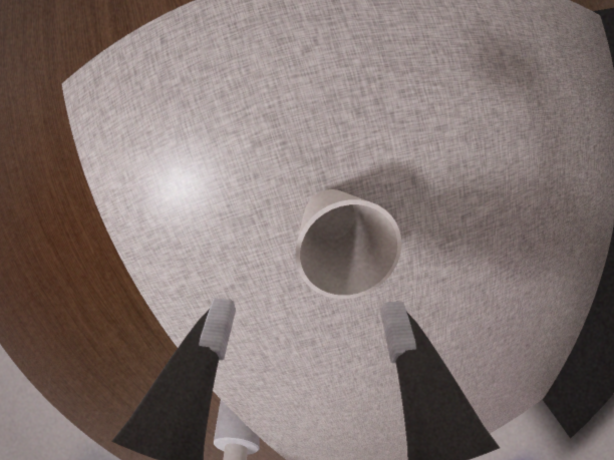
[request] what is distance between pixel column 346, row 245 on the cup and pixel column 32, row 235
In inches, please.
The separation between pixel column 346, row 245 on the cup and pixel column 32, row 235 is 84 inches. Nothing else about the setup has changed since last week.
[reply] 84 inches
